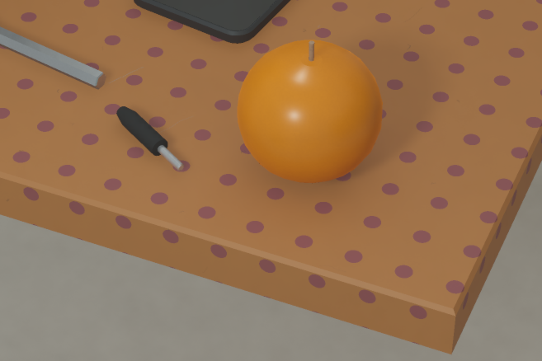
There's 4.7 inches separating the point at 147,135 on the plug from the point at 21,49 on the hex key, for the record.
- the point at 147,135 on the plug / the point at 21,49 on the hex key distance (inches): 4.7
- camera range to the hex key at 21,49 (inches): 45.3
